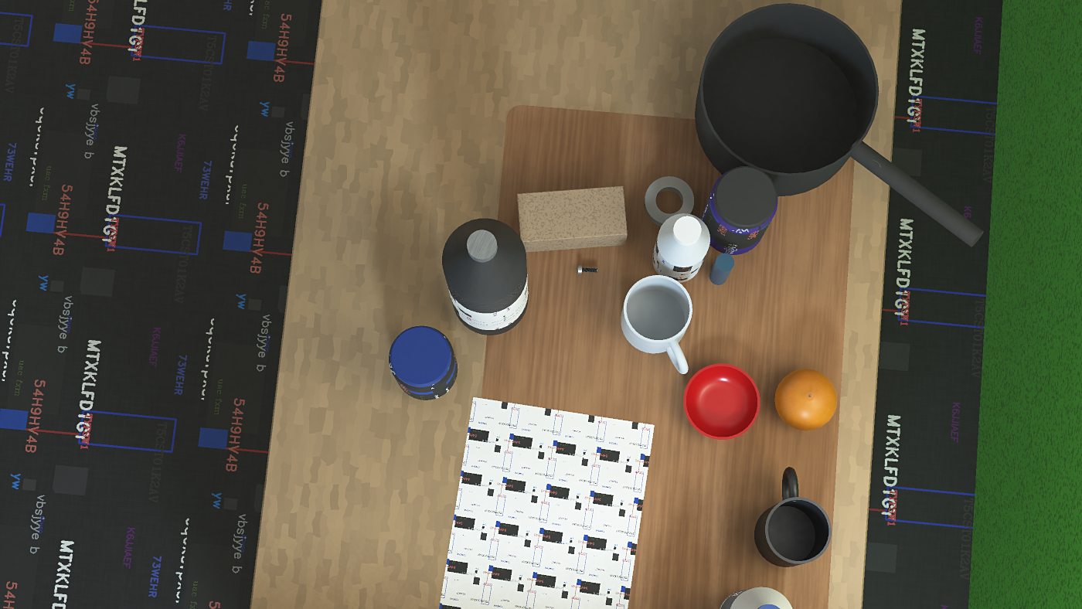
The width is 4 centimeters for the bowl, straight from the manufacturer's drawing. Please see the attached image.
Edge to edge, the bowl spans 4 centimeters.
